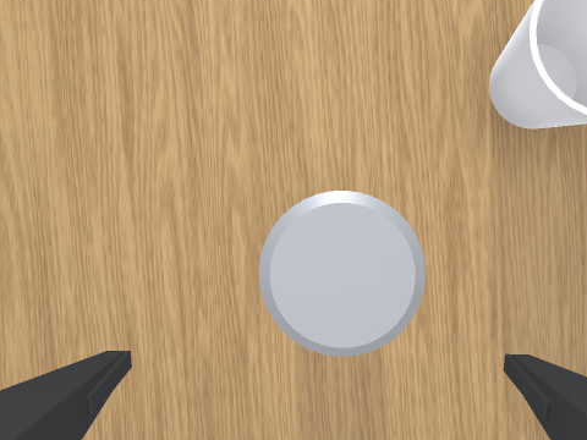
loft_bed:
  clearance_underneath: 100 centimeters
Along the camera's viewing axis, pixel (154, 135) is 27 centimeters out.
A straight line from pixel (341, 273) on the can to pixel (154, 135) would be 18.9 centimeters long.
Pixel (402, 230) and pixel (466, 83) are 17.1 centimeters apart.
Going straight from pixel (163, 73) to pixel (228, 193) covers 8.7 centimeters.
